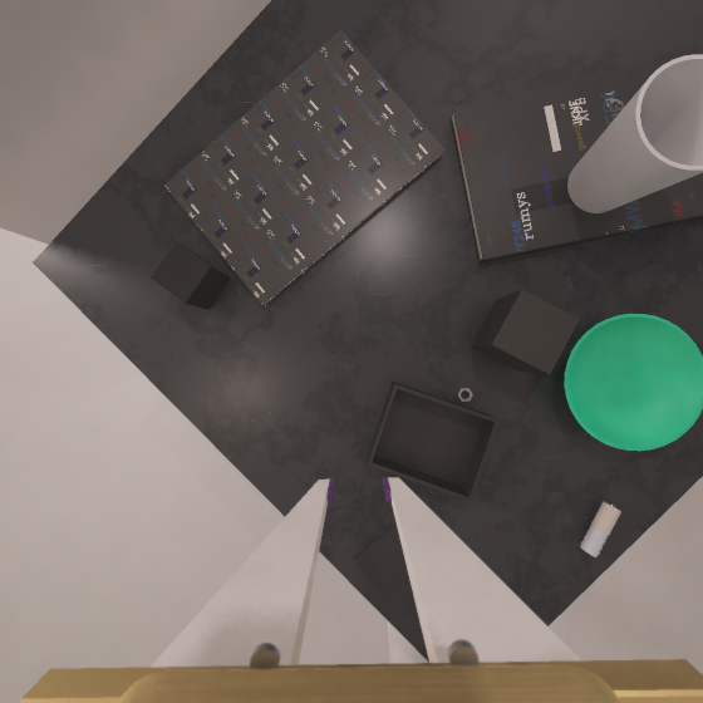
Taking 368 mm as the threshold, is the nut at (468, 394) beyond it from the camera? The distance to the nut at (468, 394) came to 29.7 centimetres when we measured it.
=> Nope.
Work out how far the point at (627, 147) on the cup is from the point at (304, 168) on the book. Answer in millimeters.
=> 261 mm.
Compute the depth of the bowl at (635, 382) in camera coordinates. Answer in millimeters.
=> 290 mm.
